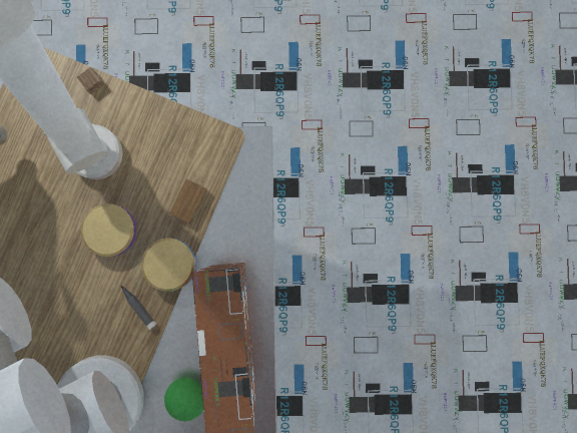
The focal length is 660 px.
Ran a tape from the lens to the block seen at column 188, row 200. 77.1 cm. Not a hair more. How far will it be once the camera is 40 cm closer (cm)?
That would be 37.1 cm.

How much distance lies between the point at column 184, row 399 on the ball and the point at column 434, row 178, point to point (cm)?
Straight line: 73.6 cm.

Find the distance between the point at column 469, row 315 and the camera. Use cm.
The depth is 127.5 cm.

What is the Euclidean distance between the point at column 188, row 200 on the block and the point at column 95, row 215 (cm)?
10.9 cm

